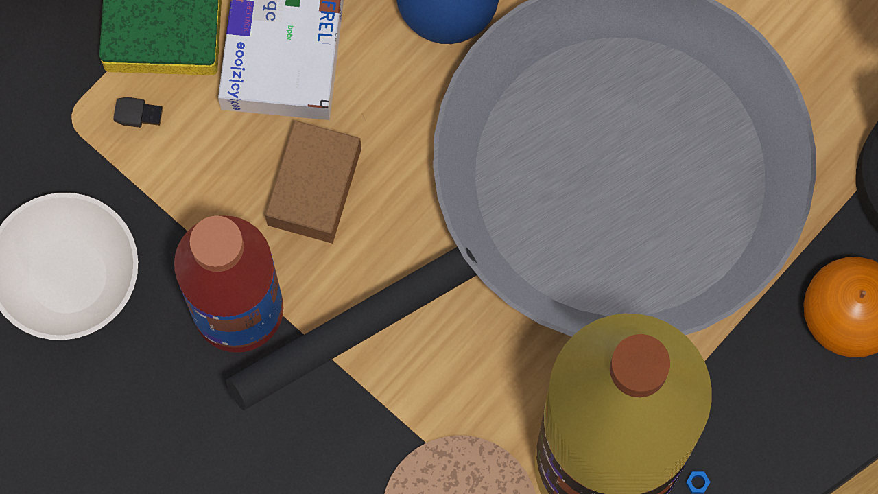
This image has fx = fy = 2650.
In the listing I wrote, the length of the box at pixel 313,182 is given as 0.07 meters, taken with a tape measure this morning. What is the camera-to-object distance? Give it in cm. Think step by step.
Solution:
Actual size ≈ 7.0 cm, as given
Opposite edges: (297, 233), (329, 130)
Size in the image = √((329 − 297)² + (233 − 130)²) = 108 px
Distance = focal length × actual size / size in the image = 2650 × 7.0 / 108 = 171.8 cm
